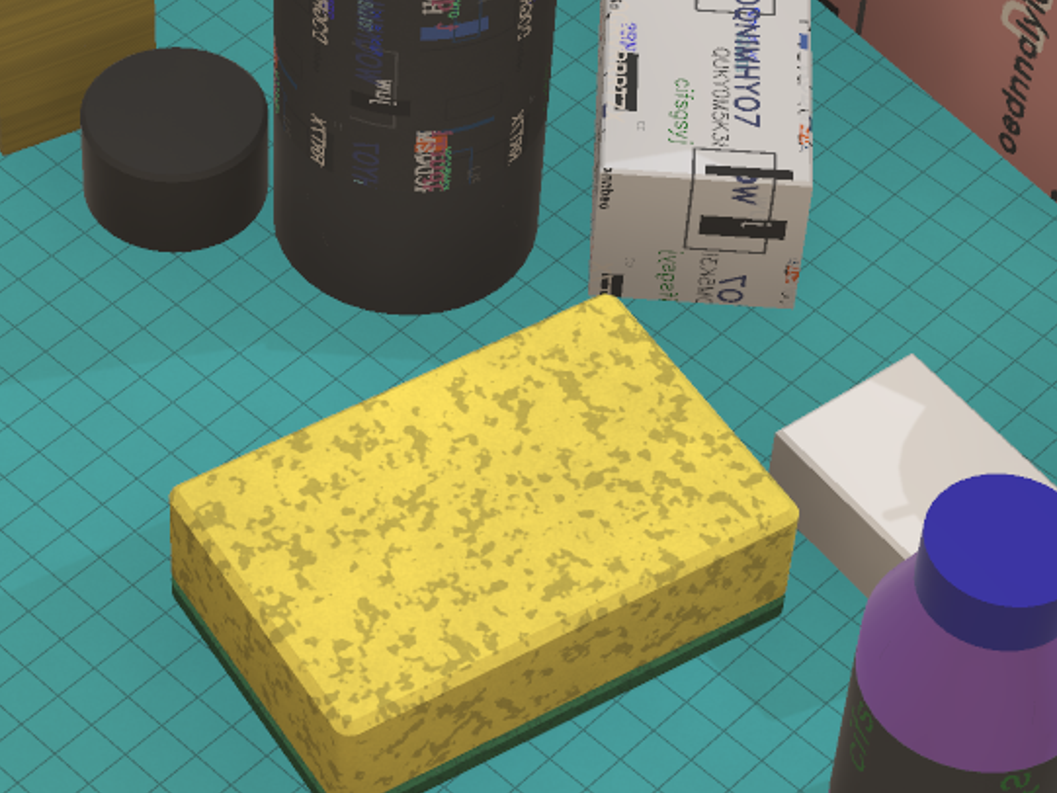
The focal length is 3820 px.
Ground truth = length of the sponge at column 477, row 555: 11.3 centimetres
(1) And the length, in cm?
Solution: 11.3 centimetres
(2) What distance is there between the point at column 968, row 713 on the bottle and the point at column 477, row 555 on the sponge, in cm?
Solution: 11.2 centimetres
